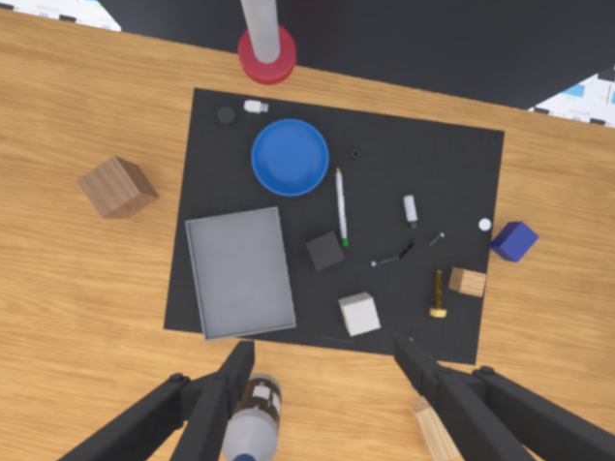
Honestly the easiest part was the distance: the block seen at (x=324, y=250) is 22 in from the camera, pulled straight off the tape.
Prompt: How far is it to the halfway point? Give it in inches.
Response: 11 in

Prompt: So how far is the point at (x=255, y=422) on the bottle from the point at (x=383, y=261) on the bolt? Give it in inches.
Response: 14.1 in

